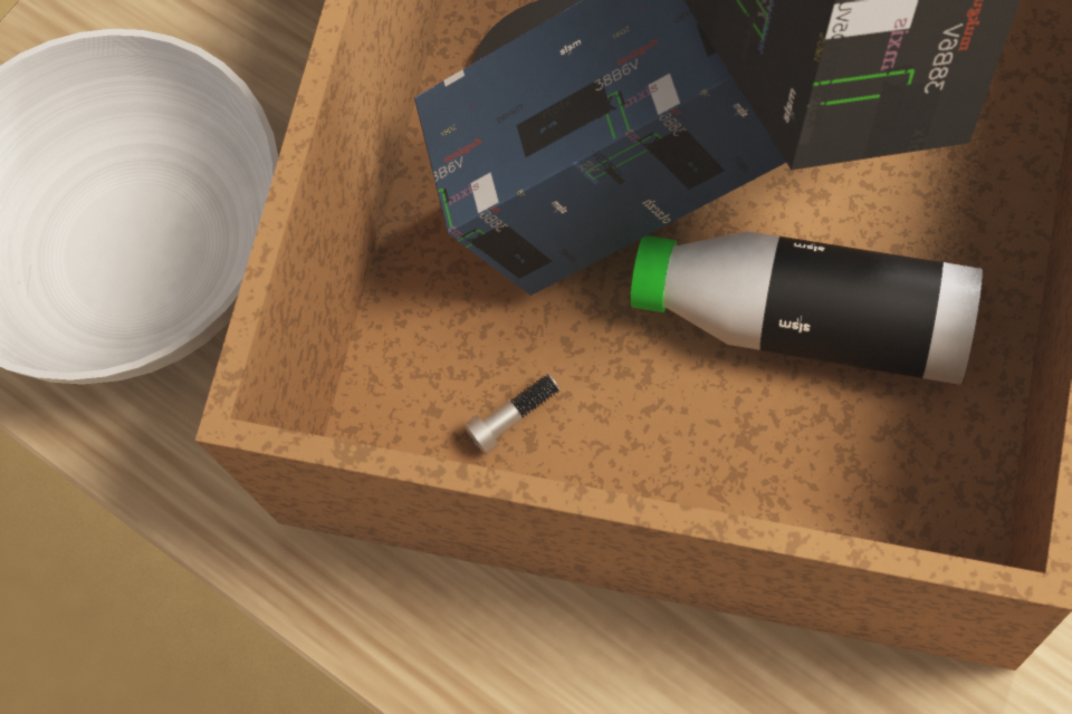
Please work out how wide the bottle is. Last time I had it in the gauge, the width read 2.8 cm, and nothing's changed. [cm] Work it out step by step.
Real size = 2.8 cm, as given
So the width is 2.8 cm.
